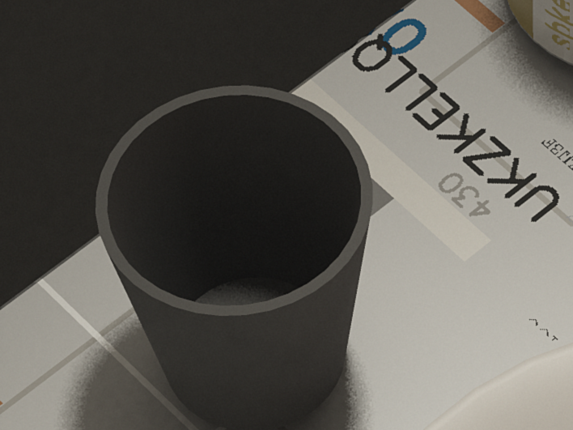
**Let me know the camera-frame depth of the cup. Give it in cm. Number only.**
100.7

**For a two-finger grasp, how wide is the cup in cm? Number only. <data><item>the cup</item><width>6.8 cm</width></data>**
6.8

